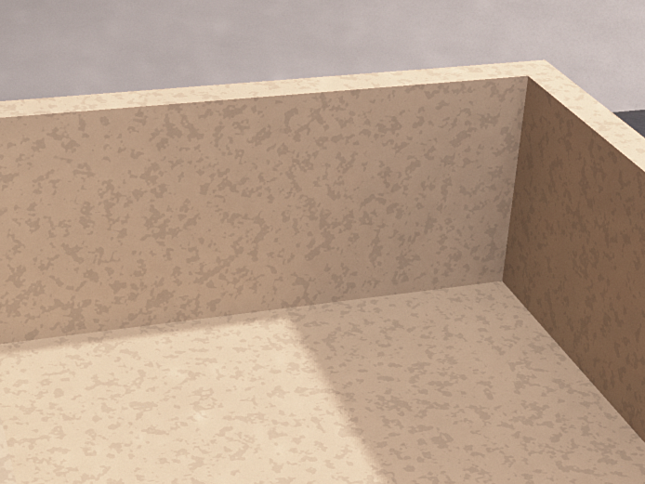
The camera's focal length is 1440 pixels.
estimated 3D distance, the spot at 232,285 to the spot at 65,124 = 7.6 centimetres
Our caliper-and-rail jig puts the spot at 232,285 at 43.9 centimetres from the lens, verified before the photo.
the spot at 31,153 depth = 39.7 centimetres
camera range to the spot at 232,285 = 43.9 centimetres
